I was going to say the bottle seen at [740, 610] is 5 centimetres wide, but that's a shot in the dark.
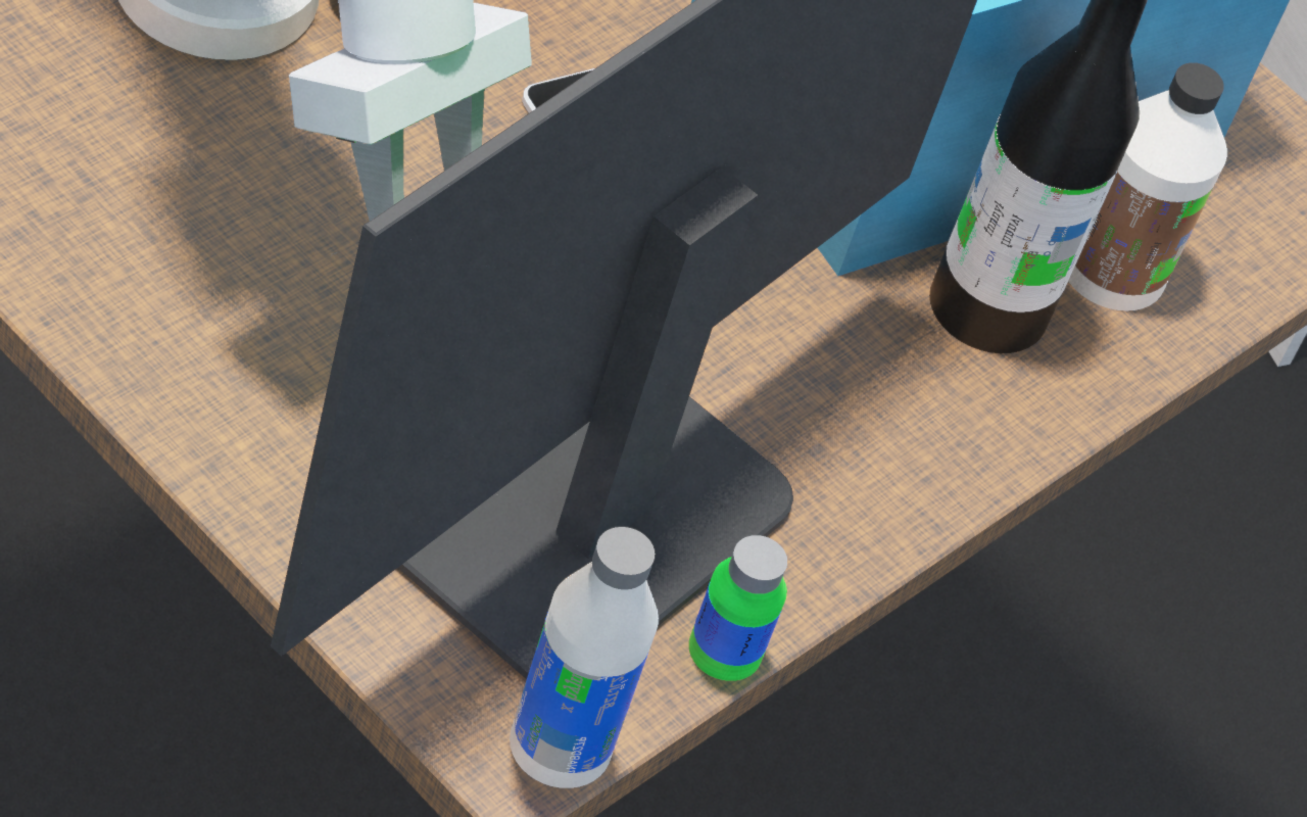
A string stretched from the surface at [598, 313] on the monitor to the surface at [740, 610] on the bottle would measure 20 centimetres.
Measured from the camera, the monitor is 190 centimetres away.
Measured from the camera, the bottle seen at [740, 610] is 199 centimetres away.
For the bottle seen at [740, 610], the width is 4 centimetres.
